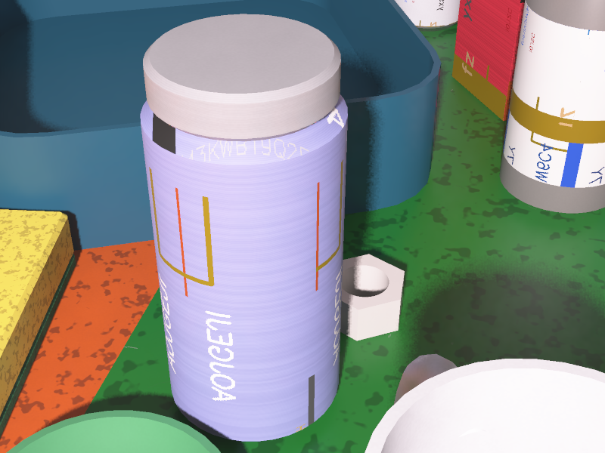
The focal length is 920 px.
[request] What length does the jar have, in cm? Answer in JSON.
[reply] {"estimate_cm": 14.6}
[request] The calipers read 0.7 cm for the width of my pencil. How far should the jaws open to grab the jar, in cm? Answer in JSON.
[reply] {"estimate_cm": 6.1}
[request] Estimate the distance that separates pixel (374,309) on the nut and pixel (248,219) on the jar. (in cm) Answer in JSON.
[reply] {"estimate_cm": 11.5}
